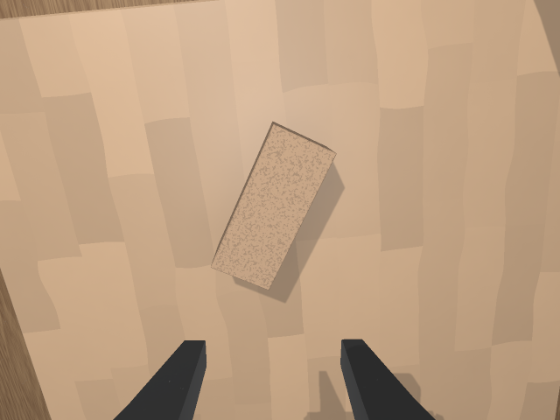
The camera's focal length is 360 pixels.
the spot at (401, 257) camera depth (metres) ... 0.386
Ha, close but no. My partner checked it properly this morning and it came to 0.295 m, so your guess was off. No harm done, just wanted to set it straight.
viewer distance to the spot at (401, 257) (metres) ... 0.295
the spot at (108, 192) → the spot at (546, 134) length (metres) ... 0.329
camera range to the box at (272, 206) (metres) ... 0.234
